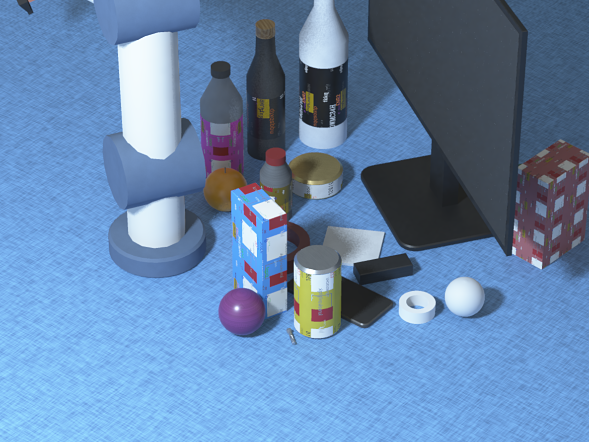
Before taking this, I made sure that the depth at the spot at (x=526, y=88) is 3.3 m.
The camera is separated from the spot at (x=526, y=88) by 3.3 m.
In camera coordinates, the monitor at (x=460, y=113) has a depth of 2.88 m.
